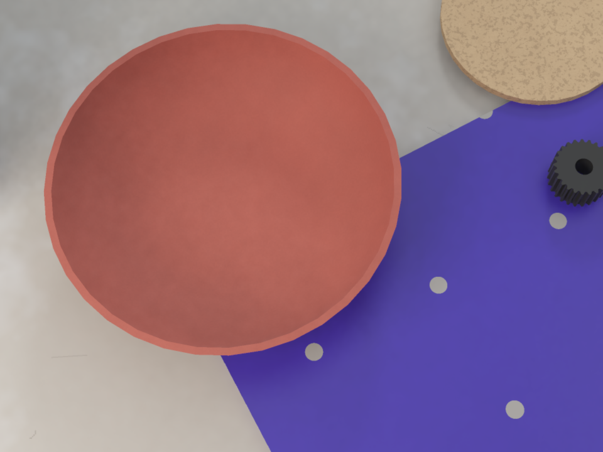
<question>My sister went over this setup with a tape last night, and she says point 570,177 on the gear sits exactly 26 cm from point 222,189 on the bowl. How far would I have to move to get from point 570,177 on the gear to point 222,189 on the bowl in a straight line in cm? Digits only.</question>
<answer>26</answer>
